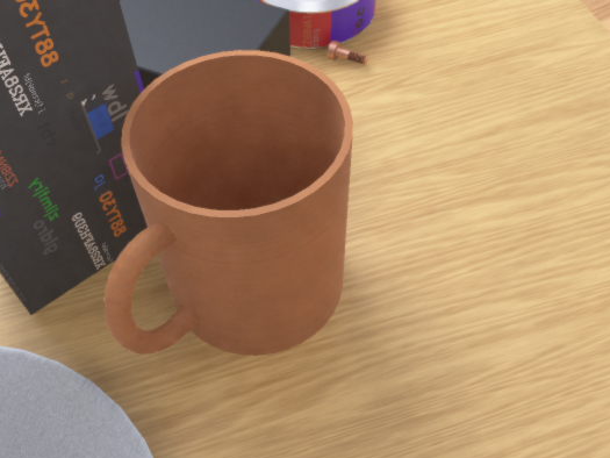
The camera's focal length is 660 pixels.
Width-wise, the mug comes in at 8 cm.
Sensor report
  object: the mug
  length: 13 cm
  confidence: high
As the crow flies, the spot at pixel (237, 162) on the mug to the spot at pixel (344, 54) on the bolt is 14 cm.
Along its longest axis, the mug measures 13 cm.
